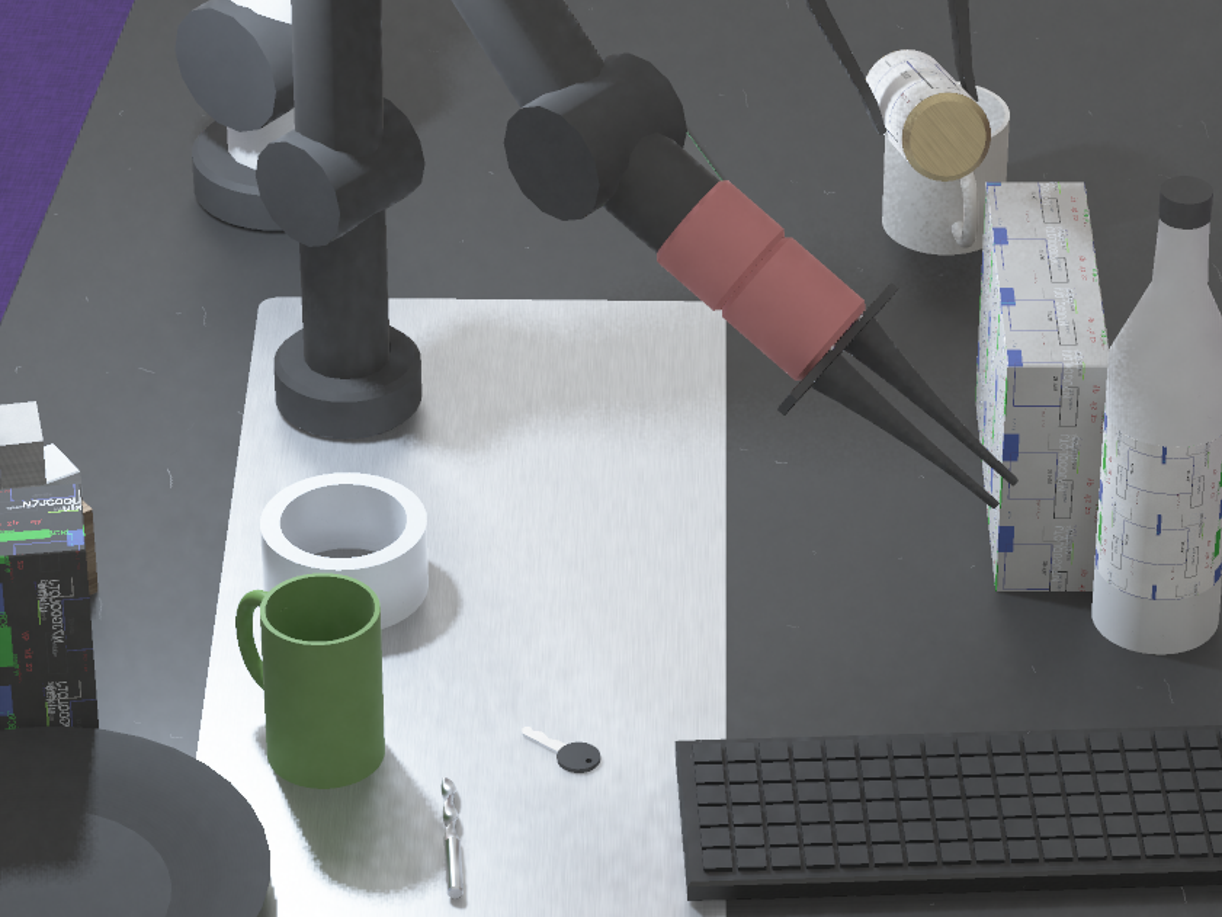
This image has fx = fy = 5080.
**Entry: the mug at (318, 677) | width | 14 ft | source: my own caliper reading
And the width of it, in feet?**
14 ft can't be right. It looks like about 0.2 ft.

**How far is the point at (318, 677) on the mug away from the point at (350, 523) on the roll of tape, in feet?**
0.8 ft

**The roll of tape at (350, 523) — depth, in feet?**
10.1 ft

